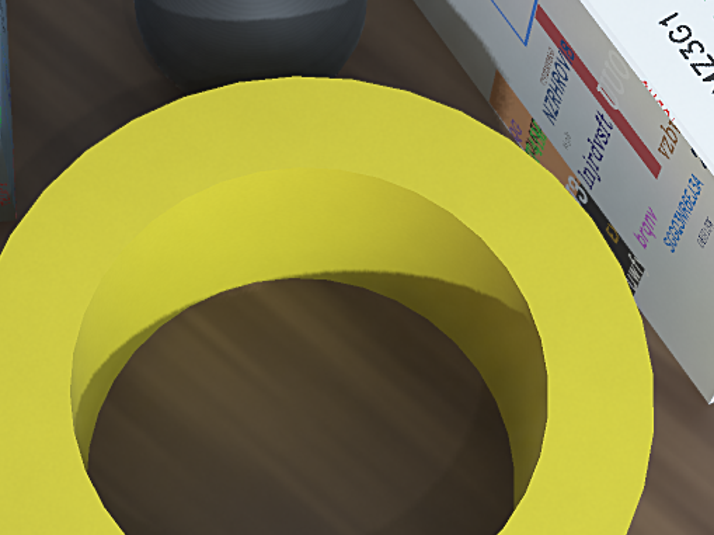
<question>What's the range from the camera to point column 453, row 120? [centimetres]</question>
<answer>~39.9cm</answer>
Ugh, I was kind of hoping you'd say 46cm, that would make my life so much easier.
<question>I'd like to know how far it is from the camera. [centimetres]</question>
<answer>~39.9cm</answer>
